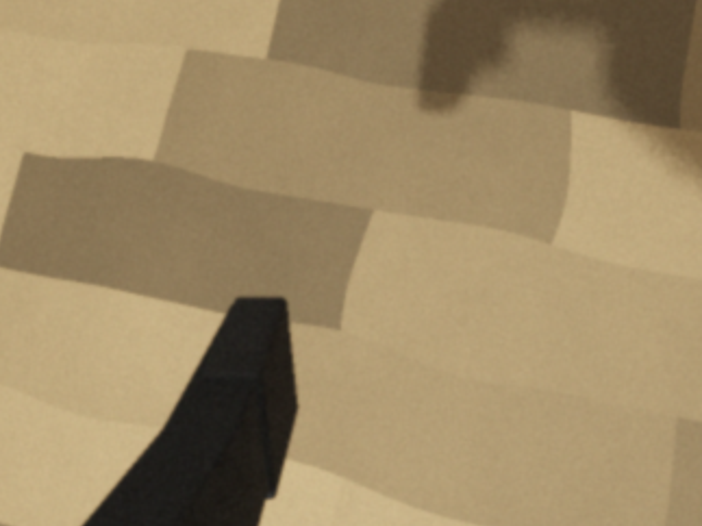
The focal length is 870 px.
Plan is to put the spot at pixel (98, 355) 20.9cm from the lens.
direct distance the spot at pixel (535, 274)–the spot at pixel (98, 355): 13.6cm
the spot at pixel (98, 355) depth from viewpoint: 27.7cm
